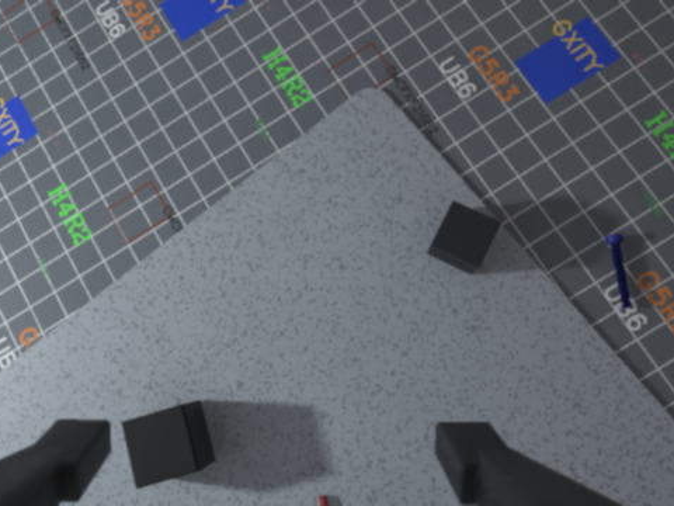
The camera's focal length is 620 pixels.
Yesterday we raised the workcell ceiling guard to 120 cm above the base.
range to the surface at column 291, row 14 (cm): 41.7
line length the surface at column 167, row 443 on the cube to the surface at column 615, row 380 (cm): 25.2
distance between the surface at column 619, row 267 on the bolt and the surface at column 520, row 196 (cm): 6.9
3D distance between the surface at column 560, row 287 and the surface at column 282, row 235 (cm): 16.8
